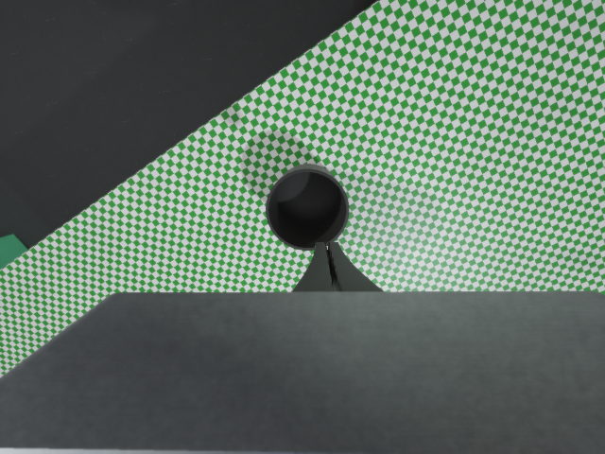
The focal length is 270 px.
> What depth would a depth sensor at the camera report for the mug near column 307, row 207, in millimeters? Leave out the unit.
346
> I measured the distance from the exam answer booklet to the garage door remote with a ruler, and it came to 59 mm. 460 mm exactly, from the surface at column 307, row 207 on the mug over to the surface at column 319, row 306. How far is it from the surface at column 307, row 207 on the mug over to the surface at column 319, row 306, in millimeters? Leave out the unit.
460
